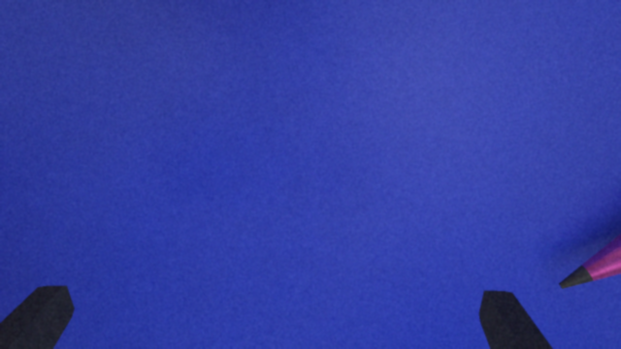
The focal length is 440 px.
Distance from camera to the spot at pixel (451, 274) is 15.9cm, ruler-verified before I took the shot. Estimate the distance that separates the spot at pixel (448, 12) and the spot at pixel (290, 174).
7cm.
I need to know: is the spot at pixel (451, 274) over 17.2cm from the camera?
No.
